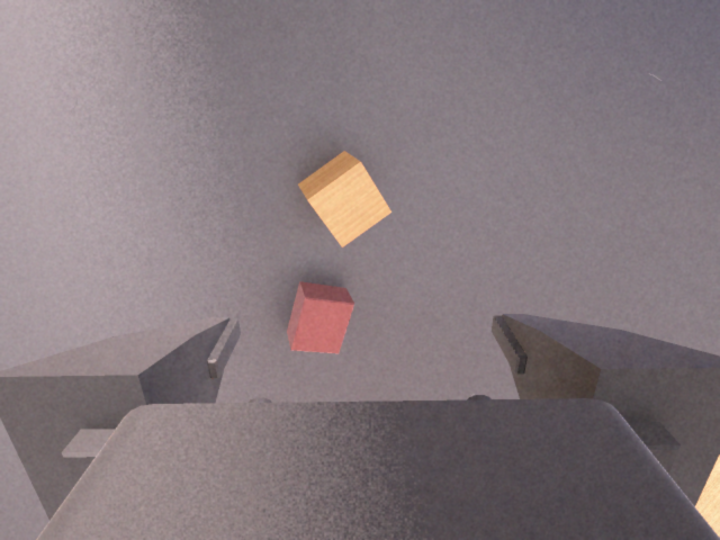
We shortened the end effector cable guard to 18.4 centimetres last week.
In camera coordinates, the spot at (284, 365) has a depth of 40.8 centimetres.
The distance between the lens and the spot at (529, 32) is 33.7 centimetres.
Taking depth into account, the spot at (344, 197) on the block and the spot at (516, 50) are 19.6 centimetres apart.
